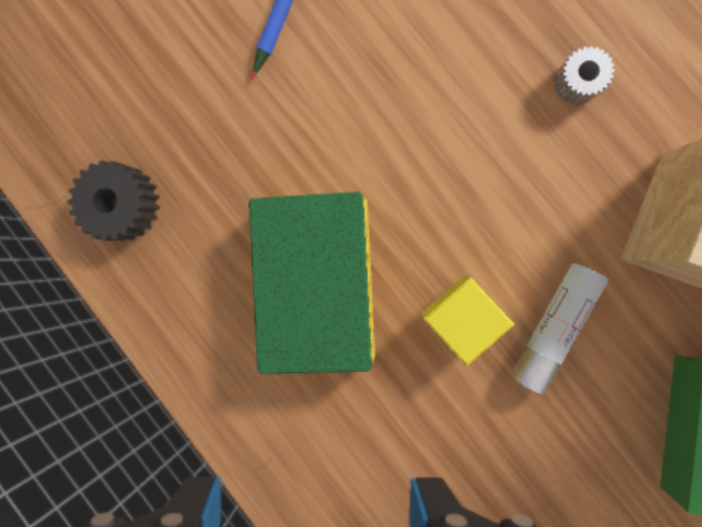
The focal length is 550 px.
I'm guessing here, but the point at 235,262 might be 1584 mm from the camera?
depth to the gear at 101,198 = 295 mm
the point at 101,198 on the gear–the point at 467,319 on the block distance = 203 mm
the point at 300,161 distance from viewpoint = 296 mm
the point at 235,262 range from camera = 300 mm
